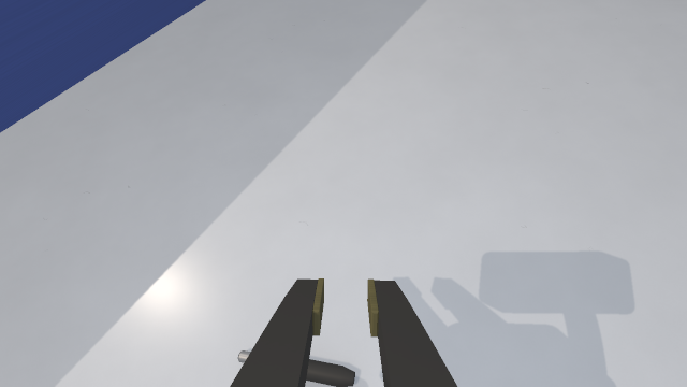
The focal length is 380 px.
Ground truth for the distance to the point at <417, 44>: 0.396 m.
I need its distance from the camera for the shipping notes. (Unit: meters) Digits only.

0.396

